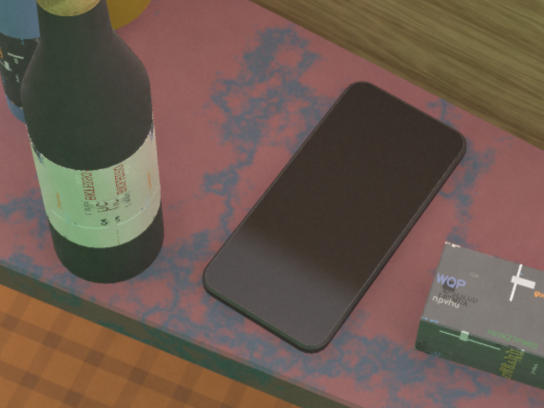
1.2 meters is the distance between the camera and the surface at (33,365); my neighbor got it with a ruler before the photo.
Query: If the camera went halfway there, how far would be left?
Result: 0.6 meters.
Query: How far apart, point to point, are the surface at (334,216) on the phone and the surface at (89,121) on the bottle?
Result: 0.145 meters.
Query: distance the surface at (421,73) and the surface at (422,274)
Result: 0.094 meters.
